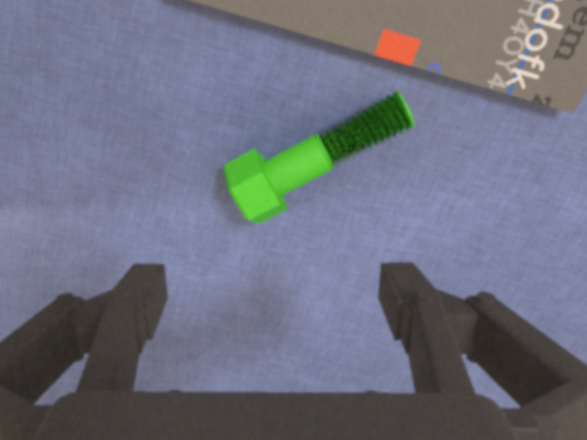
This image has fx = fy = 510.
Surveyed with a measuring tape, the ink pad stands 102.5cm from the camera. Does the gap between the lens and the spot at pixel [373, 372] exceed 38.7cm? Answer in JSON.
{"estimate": false}
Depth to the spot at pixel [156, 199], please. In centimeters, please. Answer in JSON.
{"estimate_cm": 27.8}
